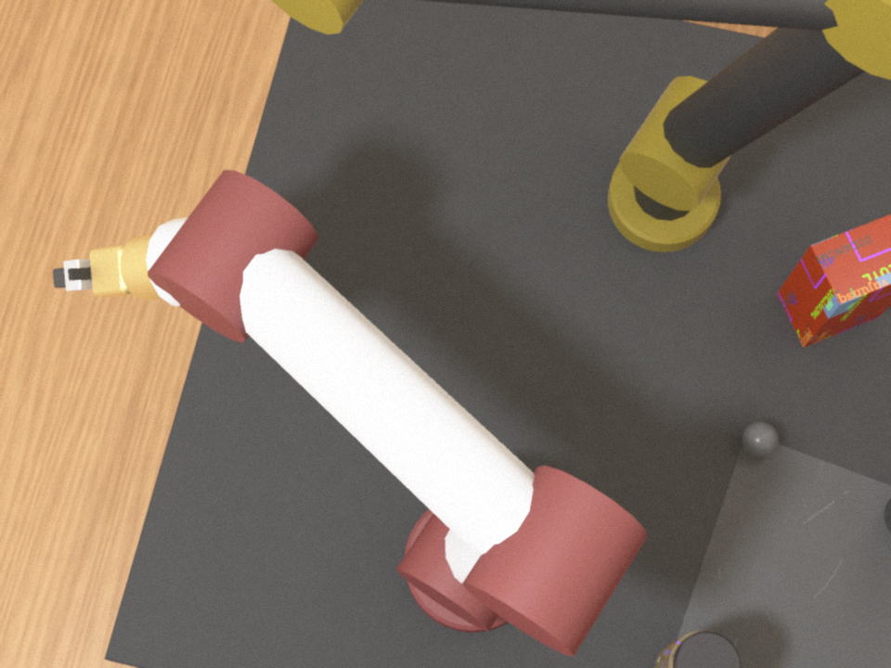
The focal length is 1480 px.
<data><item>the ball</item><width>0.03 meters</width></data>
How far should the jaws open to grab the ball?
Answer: 0.03 meters
